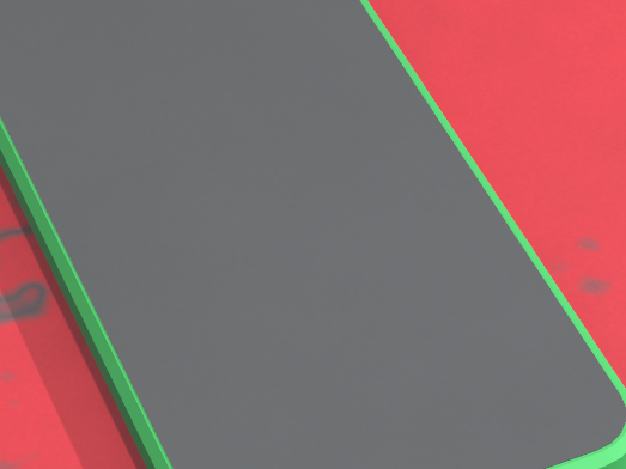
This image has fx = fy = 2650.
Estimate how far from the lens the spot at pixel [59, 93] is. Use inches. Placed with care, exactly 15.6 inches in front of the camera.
15.6
